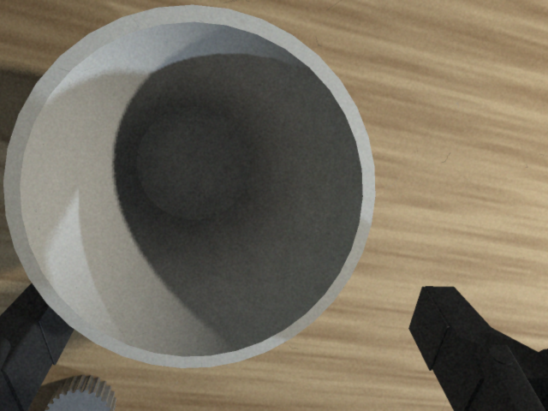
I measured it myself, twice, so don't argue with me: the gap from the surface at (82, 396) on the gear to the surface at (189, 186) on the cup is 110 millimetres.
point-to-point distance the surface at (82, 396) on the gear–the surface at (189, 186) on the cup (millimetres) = 110
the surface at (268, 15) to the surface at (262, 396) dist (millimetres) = 188
